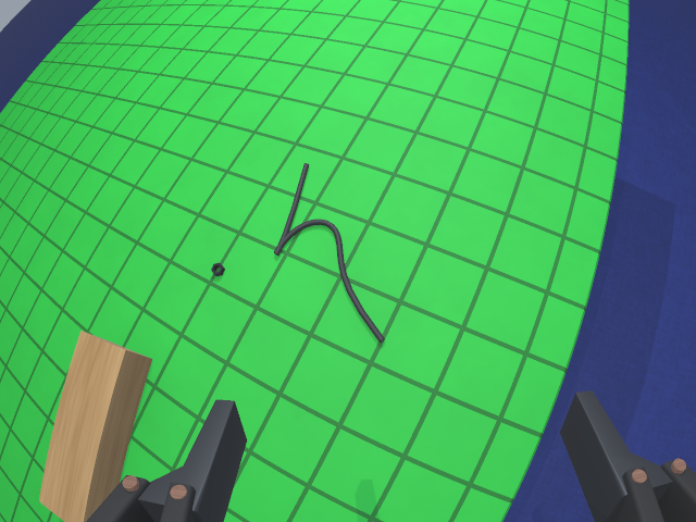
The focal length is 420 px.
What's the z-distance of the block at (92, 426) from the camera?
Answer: Roughly 10.3 inches.
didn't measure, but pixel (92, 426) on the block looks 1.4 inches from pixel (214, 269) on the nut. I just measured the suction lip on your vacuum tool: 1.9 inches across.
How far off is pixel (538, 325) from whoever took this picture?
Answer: Roughly 10.8 inches.
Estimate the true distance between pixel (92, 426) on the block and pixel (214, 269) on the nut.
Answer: Roughly 6.5 inches.
